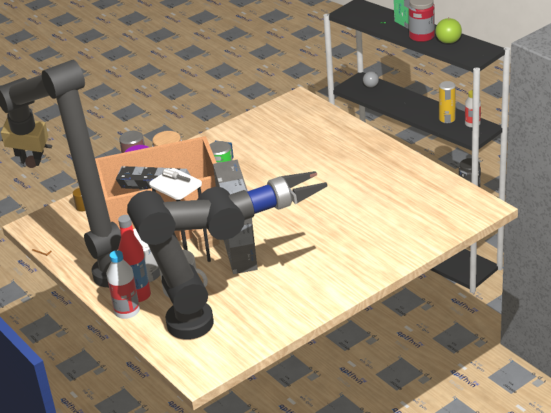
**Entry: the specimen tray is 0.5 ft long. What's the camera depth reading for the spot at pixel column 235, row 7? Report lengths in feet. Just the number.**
20.3

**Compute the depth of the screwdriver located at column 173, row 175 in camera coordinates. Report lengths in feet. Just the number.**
9.8

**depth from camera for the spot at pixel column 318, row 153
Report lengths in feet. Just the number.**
11.4

